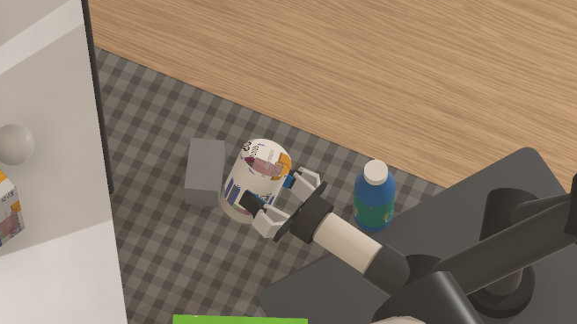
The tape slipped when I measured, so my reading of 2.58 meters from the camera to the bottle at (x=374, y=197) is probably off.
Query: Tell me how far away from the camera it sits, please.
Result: 3.35 meters.
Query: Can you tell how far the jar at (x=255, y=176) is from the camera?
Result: 3.21 meters.
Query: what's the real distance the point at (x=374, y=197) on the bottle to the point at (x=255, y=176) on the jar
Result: 0.2 meters.
